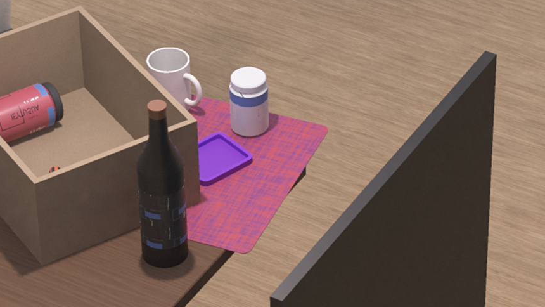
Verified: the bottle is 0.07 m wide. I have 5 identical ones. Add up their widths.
0.35 m
